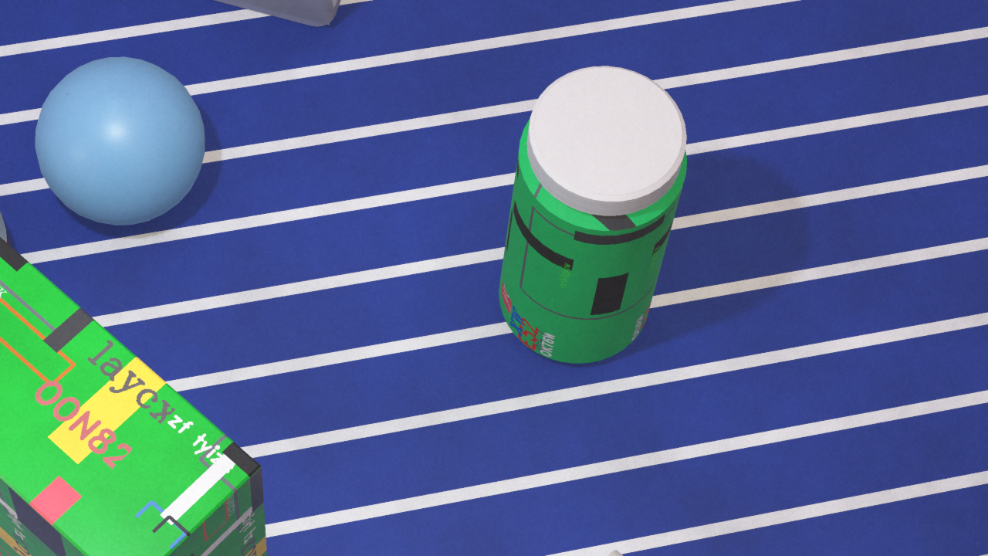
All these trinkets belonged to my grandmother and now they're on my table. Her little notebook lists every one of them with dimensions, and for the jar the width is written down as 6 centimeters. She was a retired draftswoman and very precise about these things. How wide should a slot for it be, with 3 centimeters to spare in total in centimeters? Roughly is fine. 9
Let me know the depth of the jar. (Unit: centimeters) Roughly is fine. 83
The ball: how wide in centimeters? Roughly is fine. 7
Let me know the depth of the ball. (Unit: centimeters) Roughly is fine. 91
